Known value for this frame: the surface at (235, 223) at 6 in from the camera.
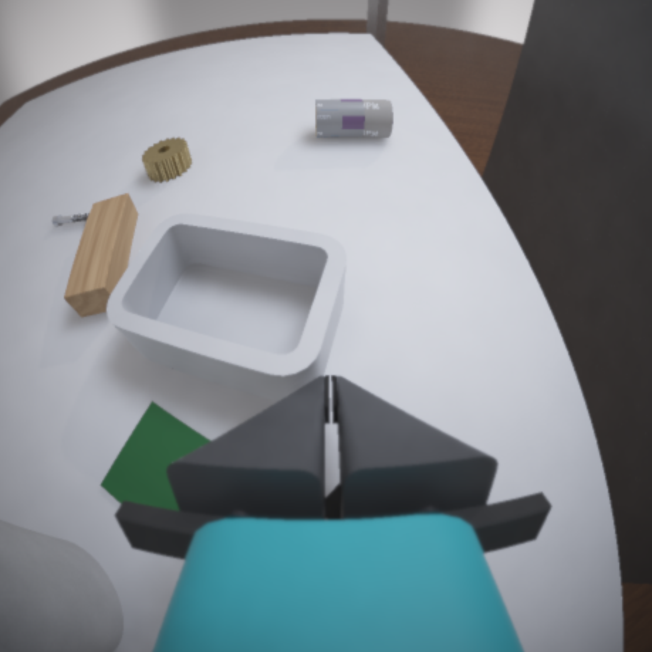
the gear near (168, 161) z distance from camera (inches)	8
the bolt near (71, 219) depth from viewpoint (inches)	8
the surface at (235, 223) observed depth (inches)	6
